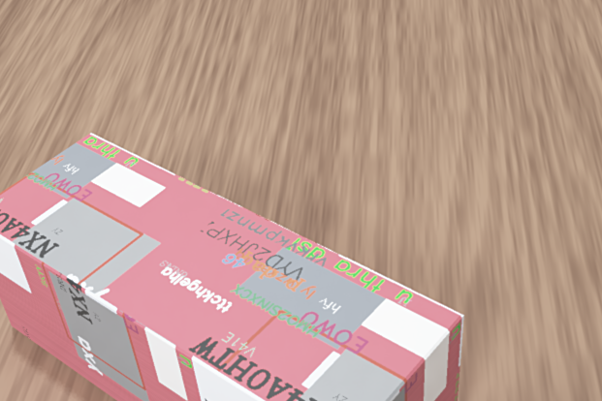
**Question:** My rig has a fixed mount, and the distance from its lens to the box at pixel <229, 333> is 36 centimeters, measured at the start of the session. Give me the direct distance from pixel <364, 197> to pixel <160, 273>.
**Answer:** 18.7 centimeters

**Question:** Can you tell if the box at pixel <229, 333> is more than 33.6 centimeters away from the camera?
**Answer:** yep

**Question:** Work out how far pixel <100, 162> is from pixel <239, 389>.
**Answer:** 16.6 centimeters

